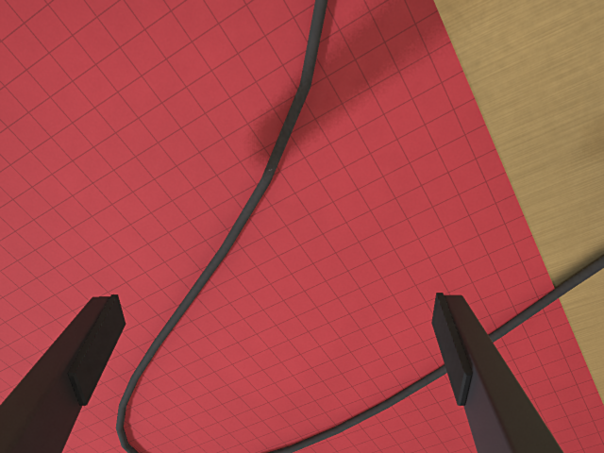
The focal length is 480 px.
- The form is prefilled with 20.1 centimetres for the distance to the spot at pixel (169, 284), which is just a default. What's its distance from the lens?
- 16.9 centimetres.
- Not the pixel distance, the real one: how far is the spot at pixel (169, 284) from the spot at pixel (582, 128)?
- 13.9 centimetres.
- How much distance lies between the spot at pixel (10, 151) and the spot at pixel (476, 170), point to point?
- 13.9 centimetres.
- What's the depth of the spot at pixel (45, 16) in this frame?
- 12.4 centimetres.
